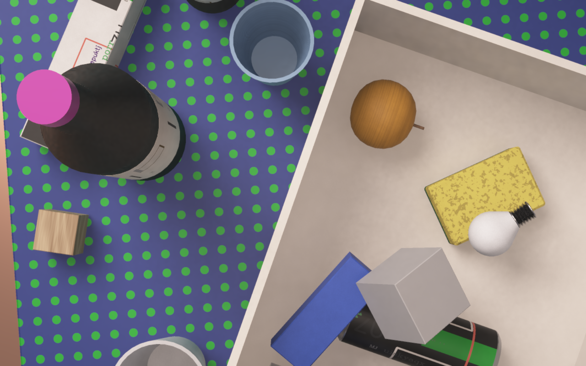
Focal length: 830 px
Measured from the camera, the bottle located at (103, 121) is 20.4 inches away.
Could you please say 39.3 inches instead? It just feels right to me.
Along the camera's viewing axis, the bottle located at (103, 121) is 20.4 inches out.
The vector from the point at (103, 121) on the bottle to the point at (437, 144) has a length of 13.3 inches.
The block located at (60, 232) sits 28.1 inches from the camera.
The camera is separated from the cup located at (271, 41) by 29.5 inches.
